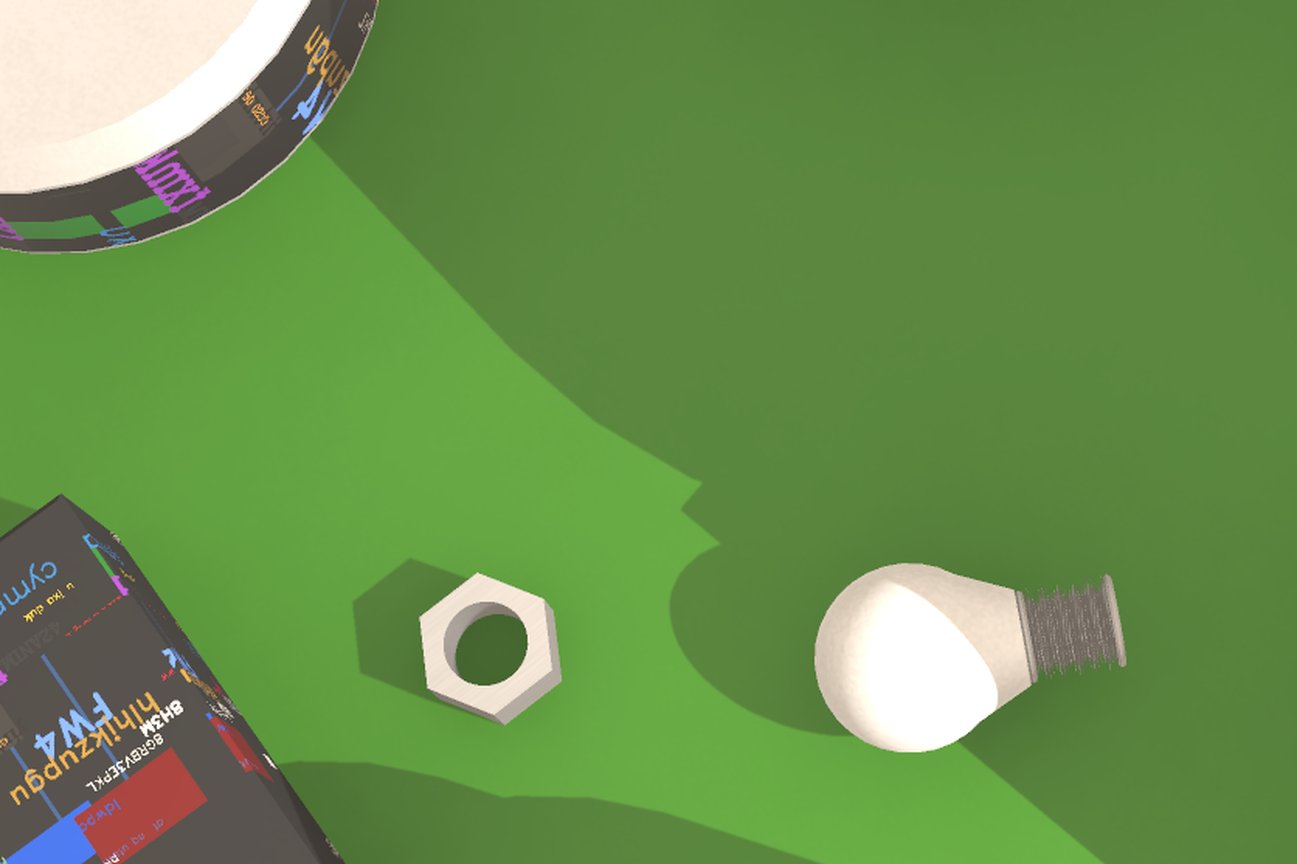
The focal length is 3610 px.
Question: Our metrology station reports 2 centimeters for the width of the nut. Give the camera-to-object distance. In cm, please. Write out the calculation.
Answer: Real size ≈ 2.0 cm, as given
Edges: (433, 693), (547, 605)
Size in the image = √((547 − 433)² + (693 − 605)²) = 144 px
Depth = focal length × real size ÷ size in the image = 3610 × 2.0 ÷ 144 = 50.1 cm
